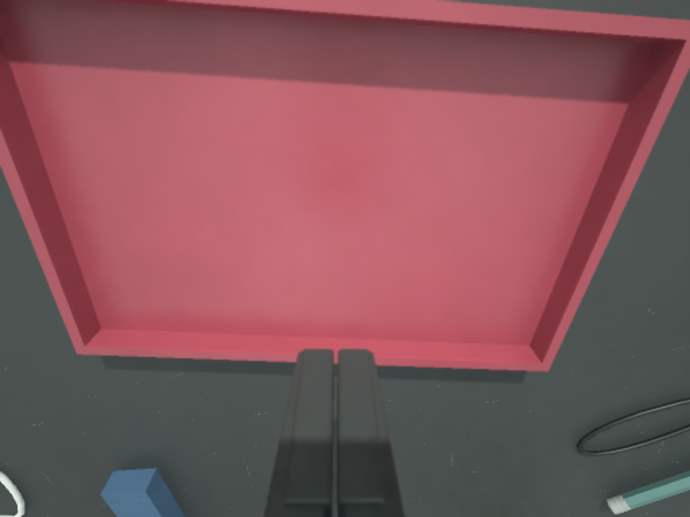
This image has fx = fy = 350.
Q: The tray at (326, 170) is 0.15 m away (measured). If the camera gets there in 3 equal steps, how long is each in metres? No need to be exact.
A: That would be 0.05 m.
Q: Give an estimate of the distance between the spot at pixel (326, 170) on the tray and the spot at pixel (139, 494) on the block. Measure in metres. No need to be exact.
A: I get 0.26 m.
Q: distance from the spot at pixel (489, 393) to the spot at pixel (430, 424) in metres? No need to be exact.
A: 0.05 m
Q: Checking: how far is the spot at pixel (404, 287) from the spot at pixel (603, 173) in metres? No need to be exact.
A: 0.1 m
